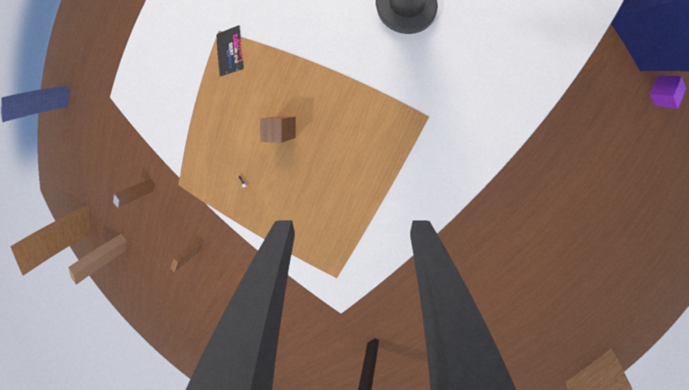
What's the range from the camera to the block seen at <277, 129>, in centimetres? 35.6
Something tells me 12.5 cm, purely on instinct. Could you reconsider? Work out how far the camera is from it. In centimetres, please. 35.6
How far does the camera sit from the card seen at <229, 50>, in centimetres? 38
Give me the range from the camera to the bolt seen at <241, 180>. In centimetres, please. 45.2
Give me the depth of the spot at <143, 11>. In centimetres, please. 37.9
